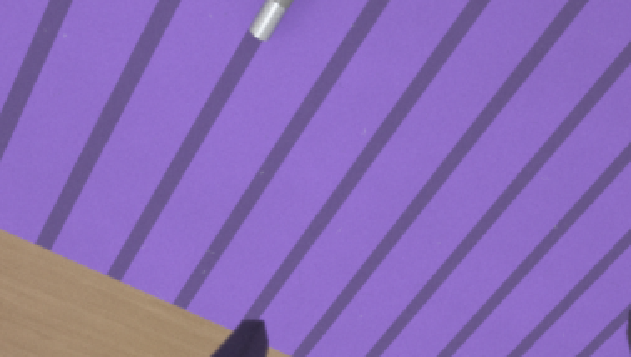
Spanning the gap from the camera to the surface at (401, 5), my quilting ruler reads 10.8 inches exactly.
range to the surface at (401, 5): 10.8 inches.
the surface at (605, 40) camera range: 10.7 inches.
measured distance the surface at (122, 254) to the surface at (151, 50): 3.9 inches.
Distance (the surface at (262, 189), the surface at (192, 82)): 2.1 inches.
